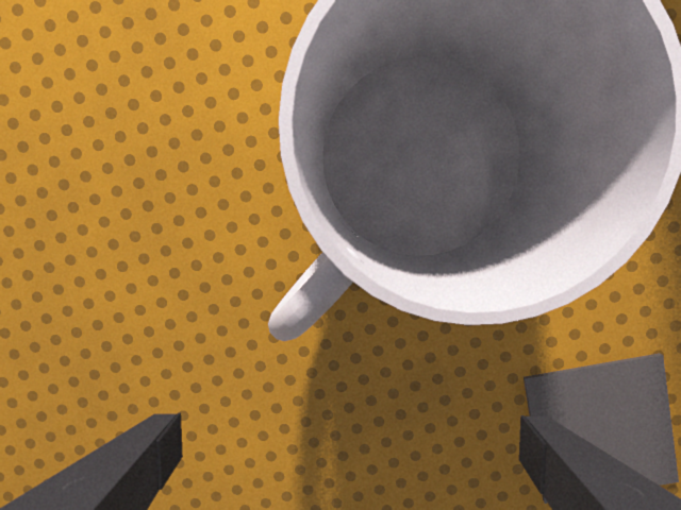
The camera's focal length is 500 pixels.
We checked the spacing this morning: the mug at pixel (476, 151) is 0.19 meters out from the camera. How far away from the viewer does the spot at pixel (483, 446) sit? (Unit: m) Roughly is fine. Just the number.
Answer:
0.21
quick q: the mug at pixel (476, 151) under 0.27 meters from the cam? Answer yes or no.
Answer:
Yes
